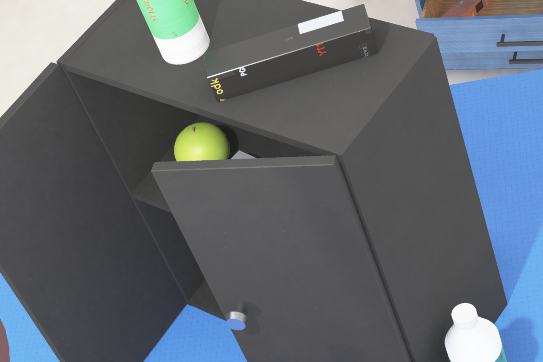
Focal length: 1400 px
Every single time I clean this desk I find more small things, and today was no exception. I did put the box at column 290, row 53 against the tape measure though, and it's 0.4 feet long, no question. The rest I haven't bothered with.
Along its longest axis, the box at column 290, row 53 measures 0.4 feet.
